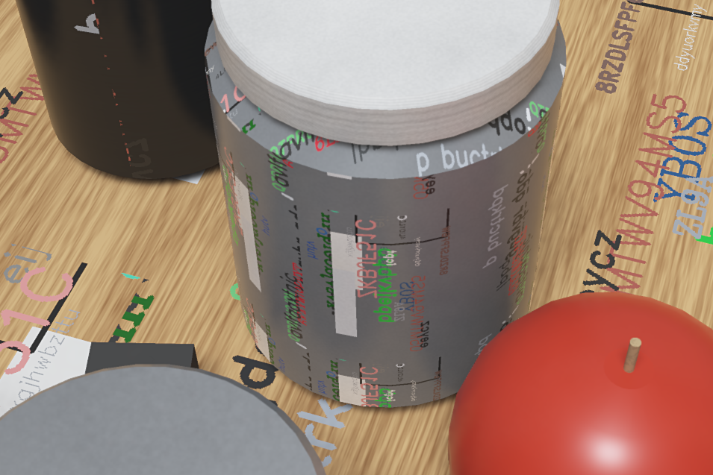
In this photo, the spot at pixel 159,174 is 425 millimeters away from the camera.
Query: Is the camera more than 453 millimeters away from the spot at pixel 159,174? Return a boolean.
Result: false
